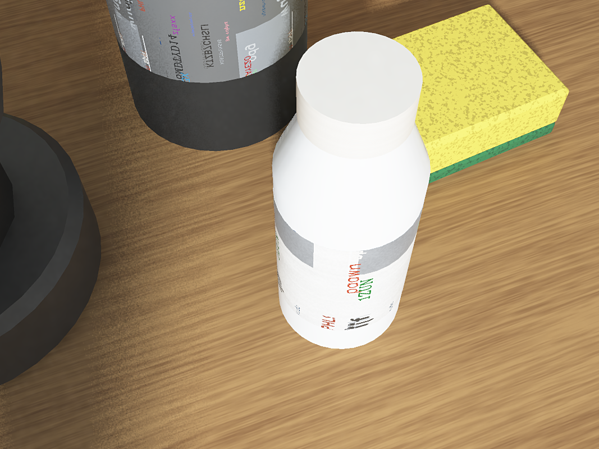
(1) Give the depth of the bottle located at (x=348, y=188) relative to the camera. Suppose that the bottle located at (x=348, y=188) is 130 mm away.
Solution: 130 mm
